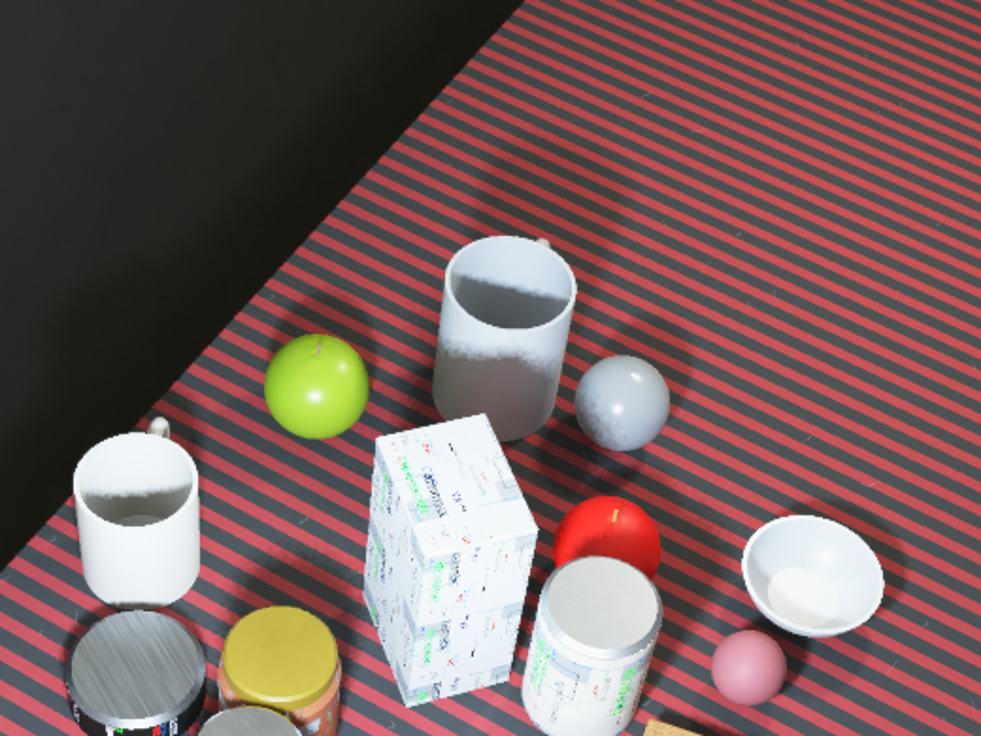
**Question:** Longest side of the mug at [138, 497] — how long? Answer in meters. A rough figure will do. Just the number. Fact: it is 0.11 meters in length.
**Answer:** 0.11

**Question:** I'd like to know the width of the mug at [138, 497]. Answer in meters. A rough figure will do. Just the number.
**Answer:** 0.07

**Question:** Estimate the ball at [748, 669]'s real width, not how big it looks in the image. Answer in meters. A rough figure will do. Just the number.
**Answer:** 0.05

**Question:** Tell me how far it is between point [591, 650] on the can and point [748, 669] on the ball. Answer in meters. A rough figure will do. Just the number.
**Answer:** 0.13

